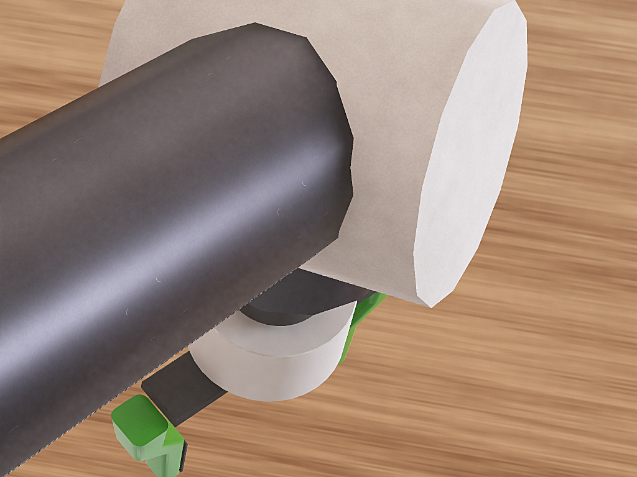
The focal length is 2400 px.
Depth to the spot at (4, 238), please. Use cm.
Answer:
approx. 63.2 cm
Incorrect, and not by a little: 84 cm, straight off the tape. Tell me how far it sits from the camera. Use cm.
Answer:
84 cm
